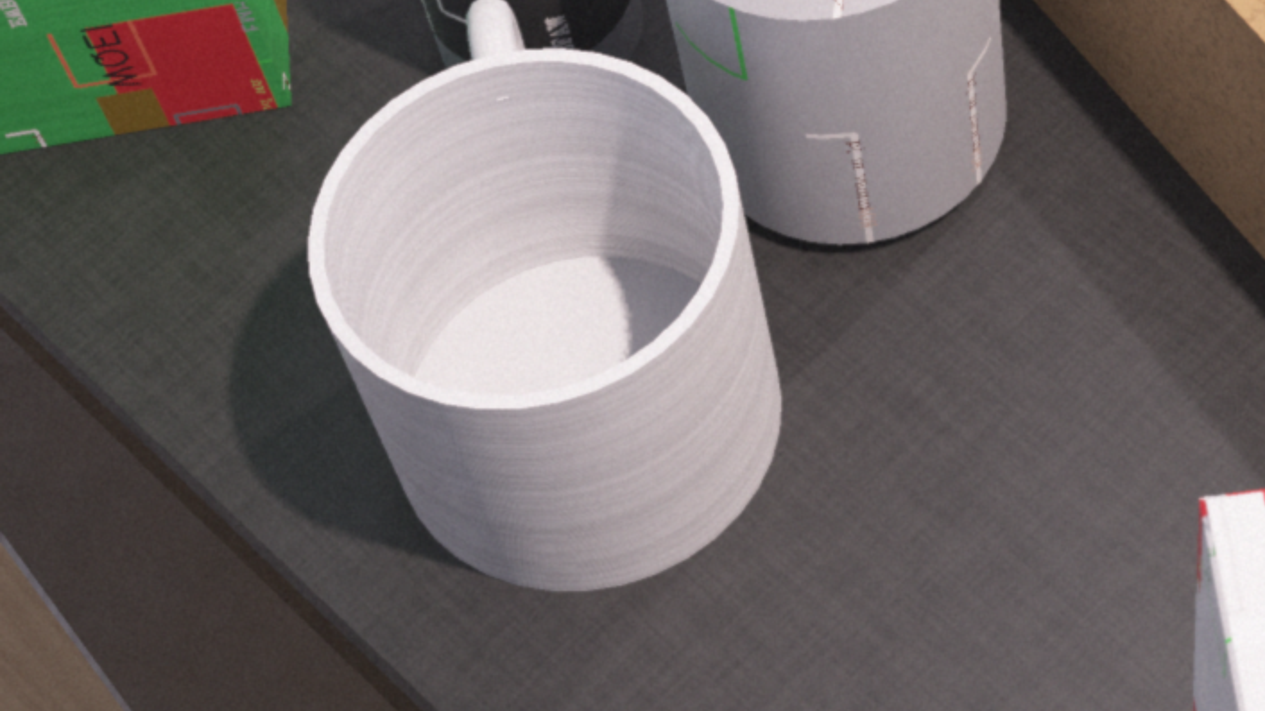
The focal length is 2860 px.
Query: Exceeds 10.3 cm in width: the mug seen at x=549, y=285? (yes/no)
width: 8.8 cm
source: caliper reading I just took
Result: No
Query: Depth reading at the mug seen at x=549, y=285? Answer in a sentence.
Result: The mug seen at x=549, y=285 has a depth from the camera of 68.3 cm.
